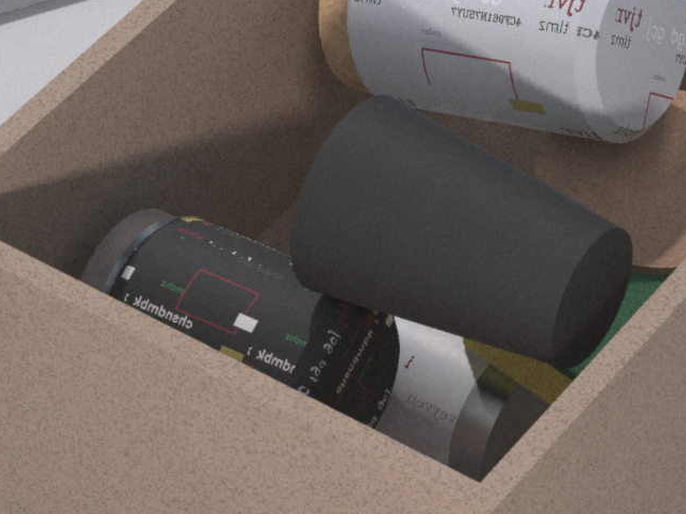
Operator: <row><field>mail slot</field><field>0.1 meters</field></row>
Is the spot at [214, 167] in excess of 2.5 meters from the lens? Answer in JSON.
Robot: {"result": false}
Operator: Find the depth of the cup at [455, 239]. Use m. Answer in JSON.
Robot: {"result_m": 1.4}
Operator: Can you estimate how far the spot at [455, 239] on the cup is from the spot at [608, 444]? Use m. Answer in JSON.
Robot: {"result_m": 0.1}
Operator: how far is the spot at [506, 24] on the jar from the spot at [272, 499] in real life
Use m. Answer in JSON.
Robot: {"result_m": 0.2}
